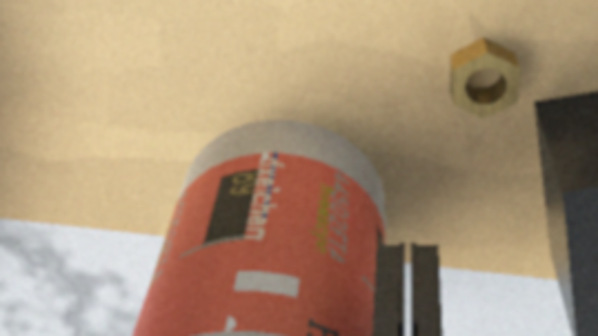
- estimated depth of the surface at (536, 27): 188 millimeters
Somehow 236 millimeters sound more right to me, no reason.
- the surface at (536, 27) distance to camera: 188 millimeters
